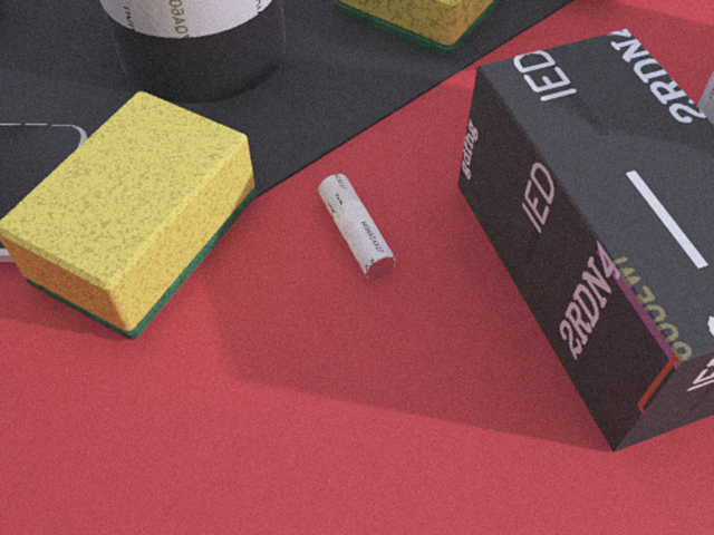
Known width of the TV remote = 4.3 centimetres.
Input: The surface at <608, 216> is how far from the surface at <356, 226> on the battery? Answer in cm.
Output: 10.8 centimeters.
